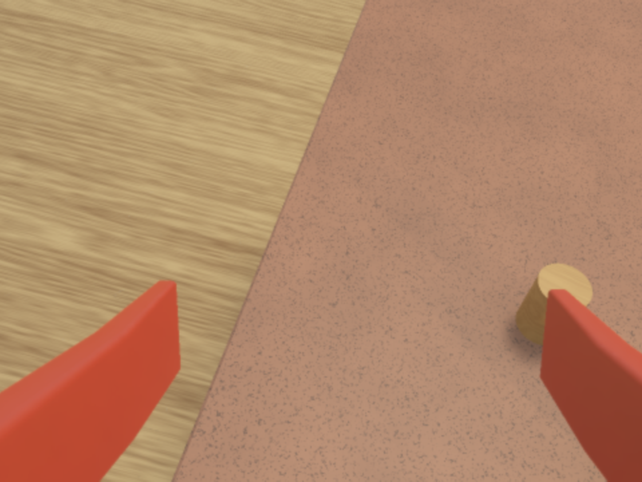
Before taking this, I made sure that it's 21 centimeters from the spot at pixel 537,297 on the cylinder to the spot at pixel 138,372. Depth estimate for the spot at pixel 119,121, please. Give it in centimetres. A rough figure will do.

About 111 centimeters

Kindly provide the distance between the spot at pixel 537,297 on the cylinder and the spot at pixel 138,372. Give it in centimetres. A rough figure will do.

21 centimeters

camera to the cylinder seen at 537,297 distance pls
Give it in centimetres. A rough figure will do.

About 26 centimeters

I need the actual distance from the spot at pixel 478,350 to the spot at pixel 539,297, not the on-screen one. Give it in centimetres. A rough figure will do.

About 4 centimeters

